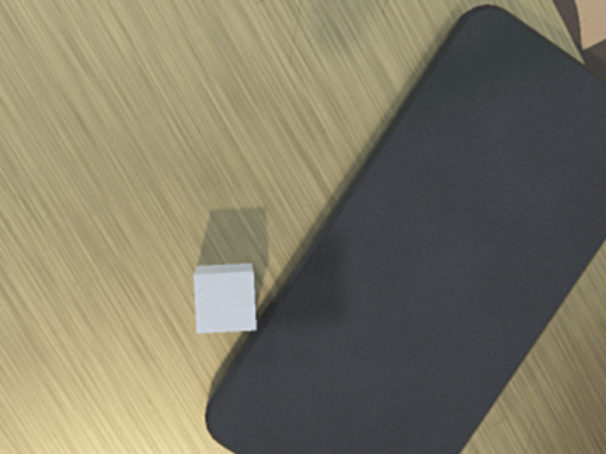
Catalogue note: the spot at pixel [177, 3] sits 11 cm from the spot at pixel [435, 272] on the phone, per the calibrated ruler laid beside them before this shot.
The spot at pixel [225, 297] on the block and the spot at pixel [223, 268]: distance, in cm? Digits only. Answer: 1.1
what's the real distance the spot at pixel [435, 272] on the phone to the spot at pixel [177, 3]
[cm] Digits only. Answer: 11
